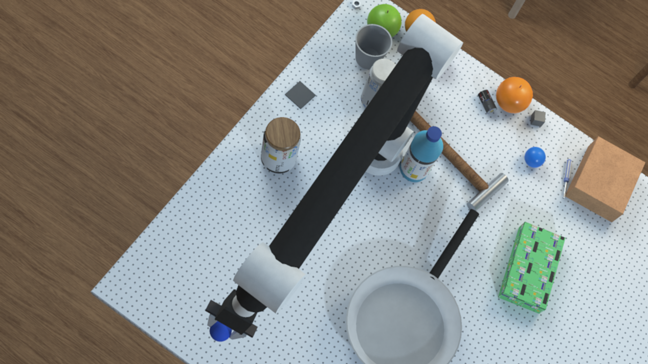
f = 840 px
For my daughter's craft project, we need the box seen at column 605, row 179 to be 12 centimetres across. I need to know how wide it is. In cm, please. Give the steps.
Depth ~ 188.5 cm
Endpoints: (578, 166), (631, 192)
Apparent size = sqrt((631 - 578)**2 + (192 - 166)**2) = 59 px
Real size = depth * apparent size / focal length = 188.5 * 59 / 840 = 13.2 cm
